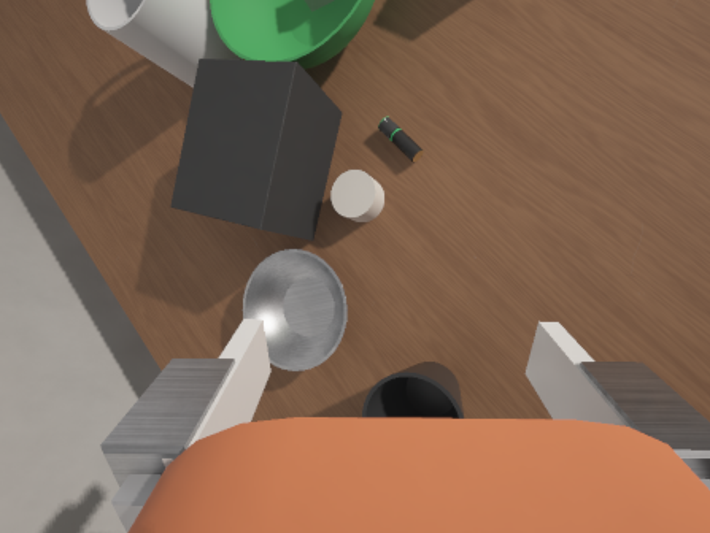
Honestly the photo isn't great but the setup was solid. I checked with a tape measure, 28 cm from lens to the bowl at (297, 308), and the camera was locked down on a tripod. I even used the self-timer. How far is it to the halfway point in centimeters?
14 centimeters

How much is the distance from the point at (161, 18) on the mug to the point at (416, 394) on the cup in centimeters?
About 32.9 centimeters

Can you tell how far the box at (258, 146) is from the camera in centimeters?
About 22 centimeters

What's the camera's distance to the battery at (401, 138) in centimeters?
About 24.2 centimeters

